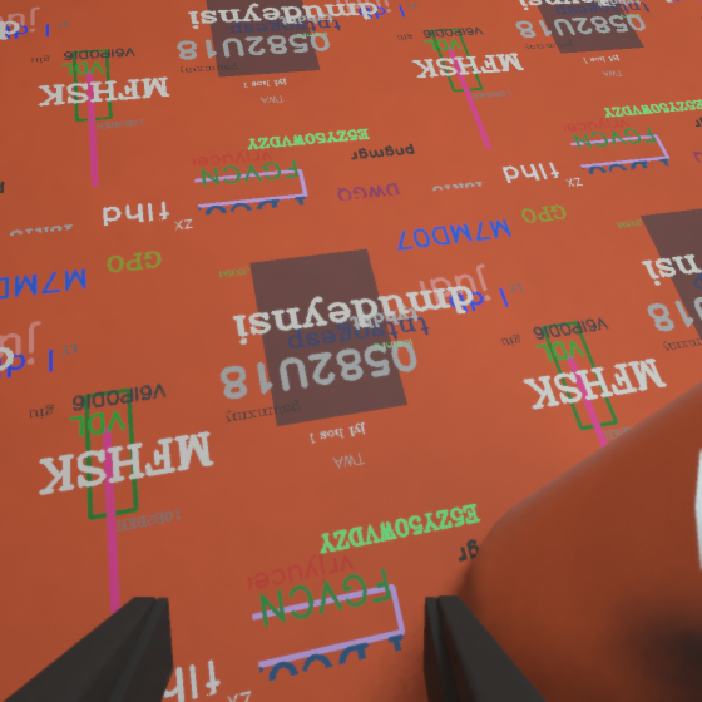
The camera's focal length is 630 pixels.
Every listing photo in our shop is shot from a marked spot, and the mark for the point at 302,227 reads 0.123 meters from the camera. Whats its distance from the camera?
0.123 meters.
